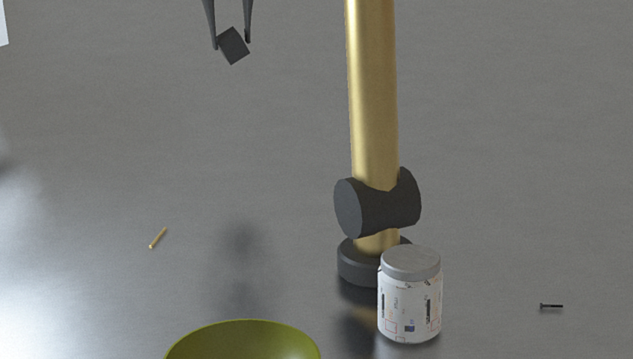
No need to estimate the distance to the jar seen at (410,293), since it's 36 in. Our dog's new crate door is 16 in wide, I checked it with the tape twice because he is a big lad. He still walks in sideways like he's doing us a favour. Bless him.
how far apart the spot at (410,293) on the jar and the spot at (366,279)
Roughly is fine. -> It comes to 5 in.
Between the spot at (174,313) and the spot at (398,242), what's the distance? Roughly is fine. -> 9 in
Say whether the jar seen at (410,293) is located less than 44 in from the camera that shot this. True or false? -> true
